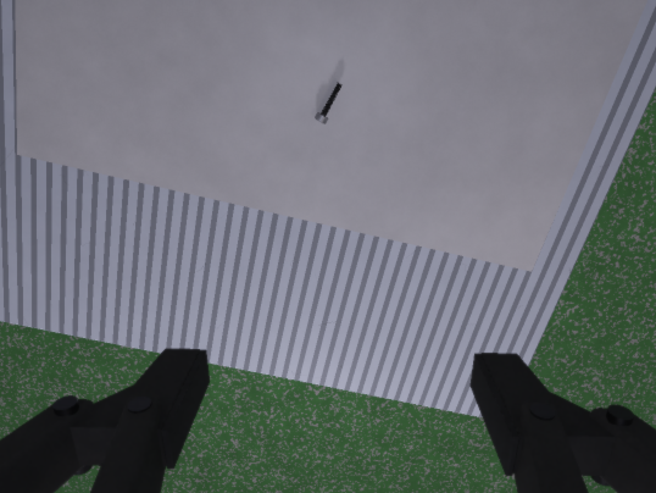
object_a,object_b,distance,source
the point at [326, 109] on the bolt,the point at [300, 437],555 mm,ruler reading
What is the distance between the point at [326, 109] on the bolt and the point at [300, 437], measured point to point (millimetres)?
According to the information above, 555 mm.
